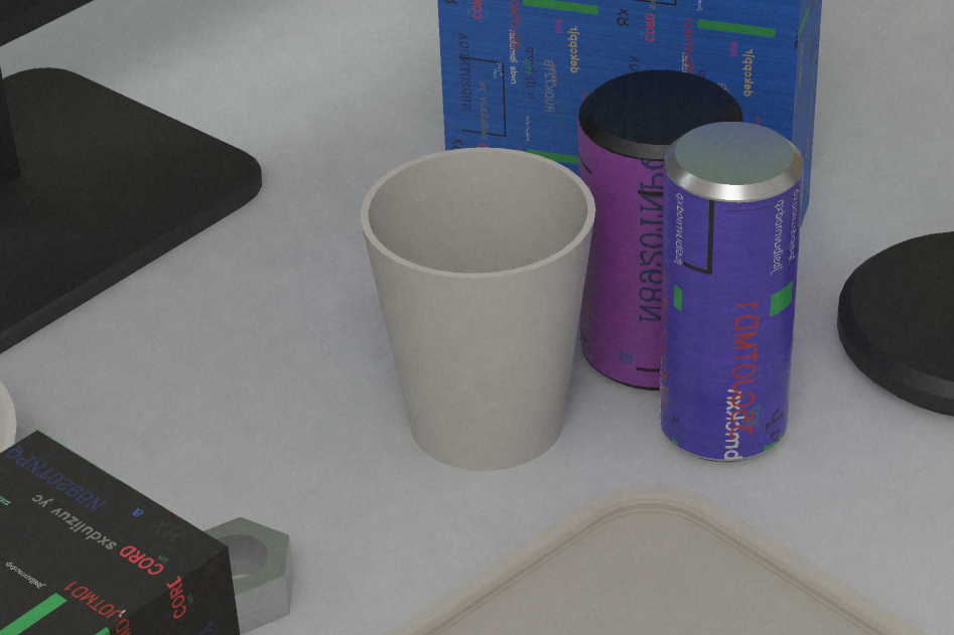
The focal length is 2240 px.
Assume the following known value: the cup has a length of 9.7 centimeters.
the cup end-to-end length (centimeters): 9.7
